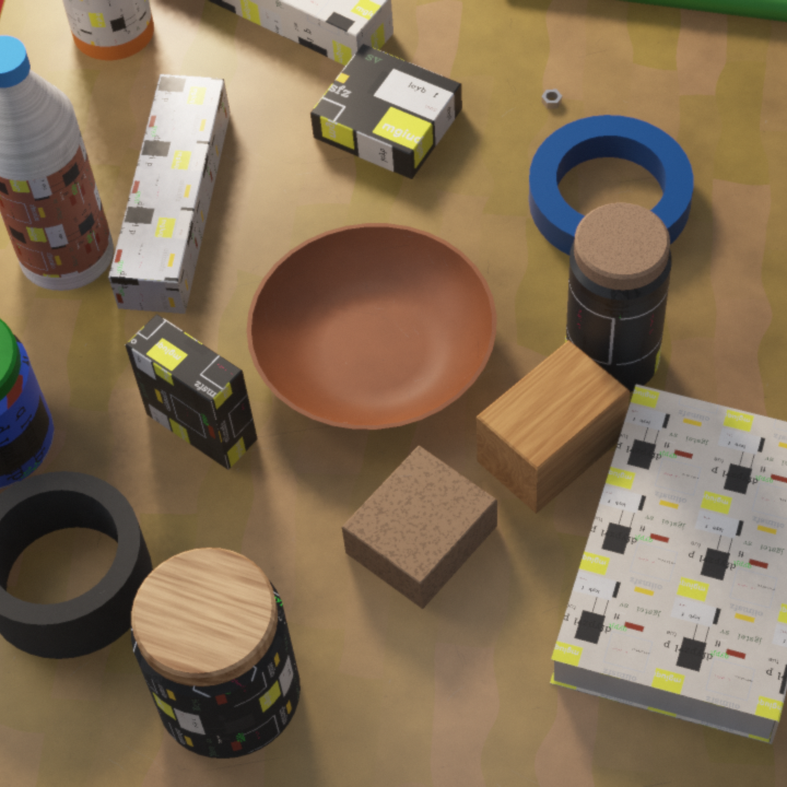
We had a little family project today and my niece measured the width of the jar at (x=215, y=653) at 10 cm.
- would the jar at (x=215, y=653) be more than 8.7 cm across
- yes
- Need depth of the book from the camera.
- The depth is 138.2 cm.
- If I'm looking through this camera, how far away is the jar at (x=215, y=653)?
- Depth: 123.2 cm.
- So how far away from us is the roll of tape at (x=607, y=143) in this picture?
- The camera is 162.7 cm from the roll of tape at (x=607, y=143).
